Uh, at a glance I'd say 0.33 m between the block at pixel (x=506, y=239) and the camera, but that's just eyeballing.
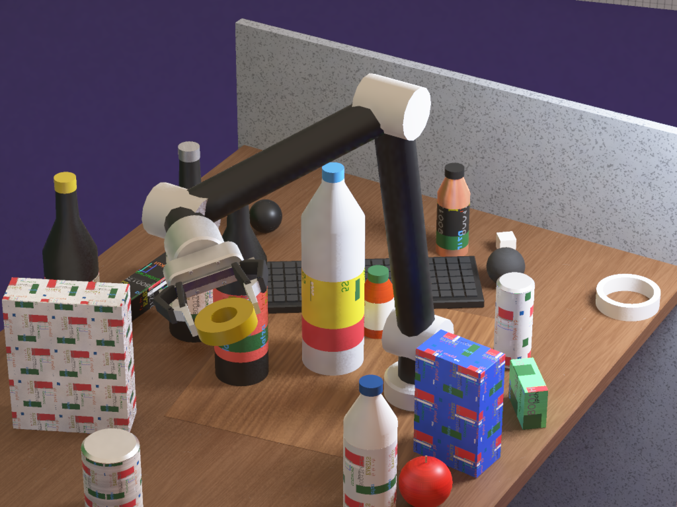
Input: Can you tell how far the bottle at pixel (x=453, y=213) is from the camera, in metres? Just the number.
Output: 3.39
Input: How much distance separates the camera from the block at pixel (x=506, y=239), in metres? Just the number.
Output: 3.43
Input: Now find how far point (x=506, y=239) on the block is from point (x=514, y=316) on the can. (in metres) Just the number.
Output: 0.33
